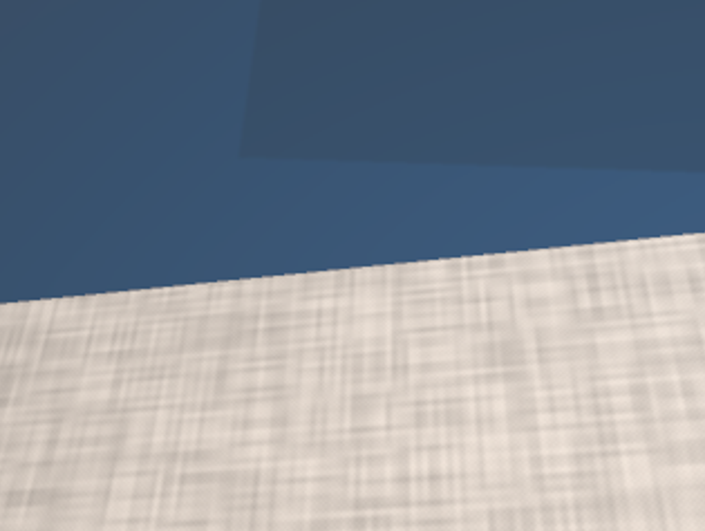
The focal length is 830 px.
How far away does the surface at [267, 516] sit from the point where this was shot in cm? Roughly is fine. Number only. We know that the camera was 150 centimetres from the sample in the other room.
27
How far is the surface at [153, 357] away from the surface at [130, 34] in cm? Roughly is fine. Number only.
160
